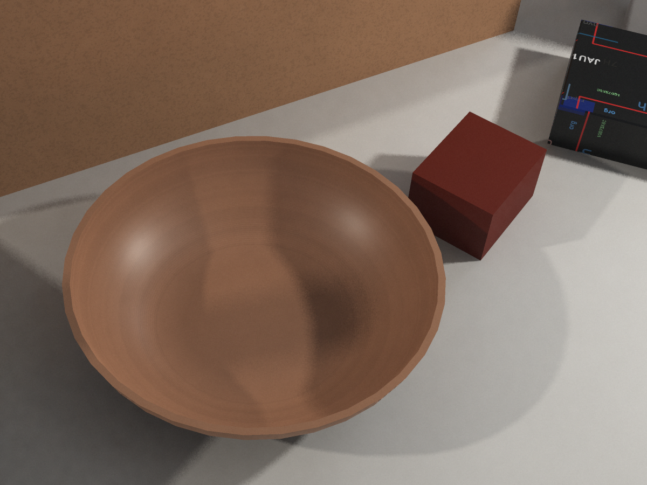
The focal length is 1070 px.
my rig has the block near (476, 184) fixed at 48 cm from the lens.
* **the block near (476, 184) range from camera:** 48 cm
